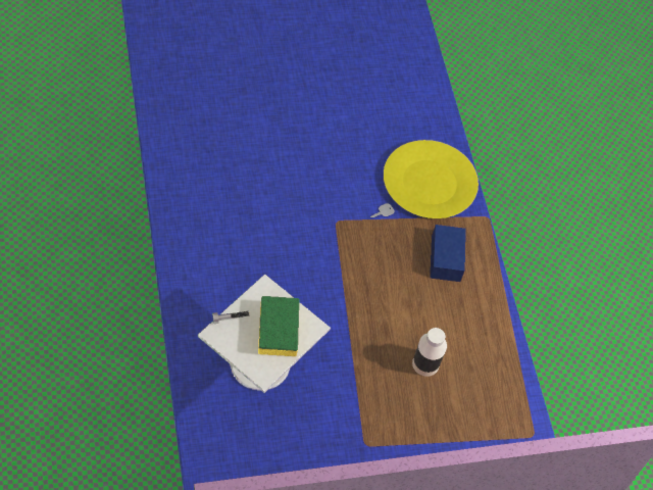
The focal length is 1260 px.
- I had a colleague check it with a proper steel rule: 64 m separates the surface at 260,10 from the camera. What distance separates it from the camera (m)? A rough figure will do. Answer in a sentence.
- About 2.7 m, going by the photo. Is 64 m a typo?
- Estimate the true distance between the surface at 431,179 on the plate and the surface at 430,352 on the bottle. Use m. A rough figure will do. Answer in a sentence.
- It comes to 0.4 m.
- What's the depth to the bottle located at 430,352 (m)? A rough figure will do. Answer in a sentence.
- I'd say 2.2 m.
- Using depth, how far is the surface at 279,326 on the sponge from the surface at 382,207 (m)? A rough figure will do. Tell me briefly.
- approx 0.4 m
